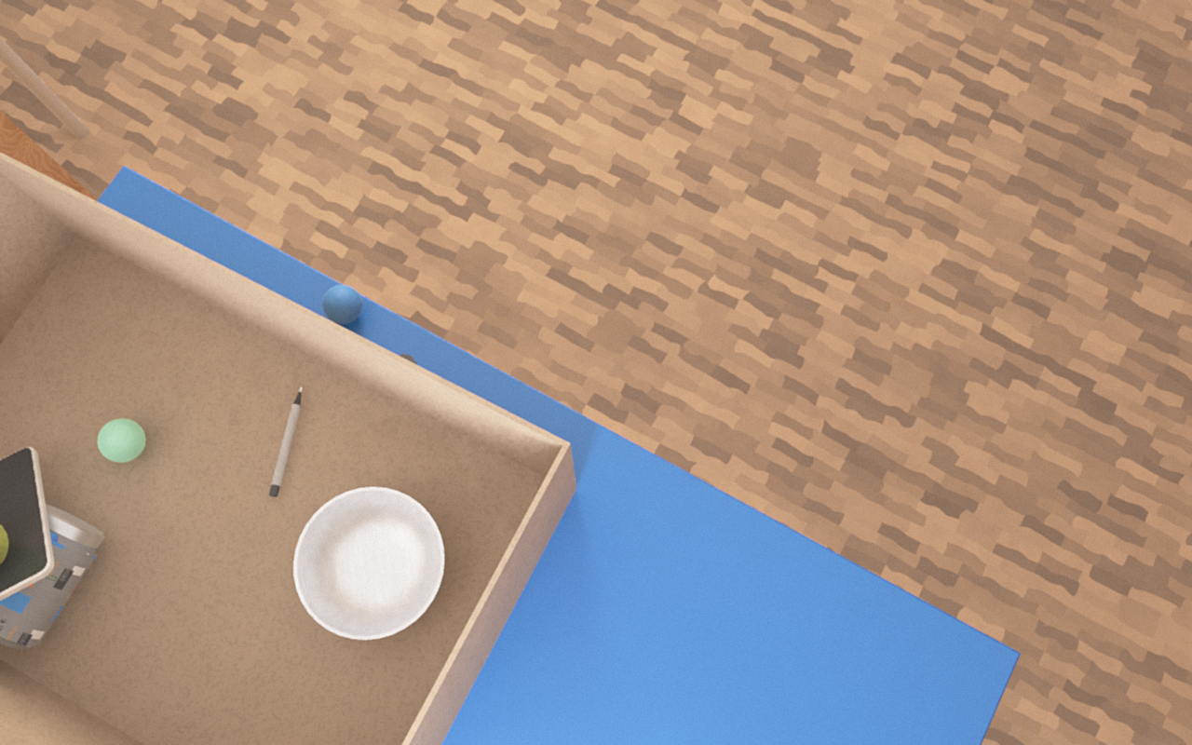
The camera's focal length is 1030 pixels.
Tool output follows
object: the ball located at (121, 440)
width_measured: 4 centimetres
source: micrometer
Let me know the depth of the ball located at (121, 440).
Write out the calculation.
Real size = 4.0 cm (your figure)
Opposite edges: (105, 456), (137, 424)
Size in the image = sqrt((137 - 105)^2 + (456 - 424)^2) = 45 px
Depth = focal length * real size / size in the image = 1030 * 4.0 / 45 = 91.6 cm
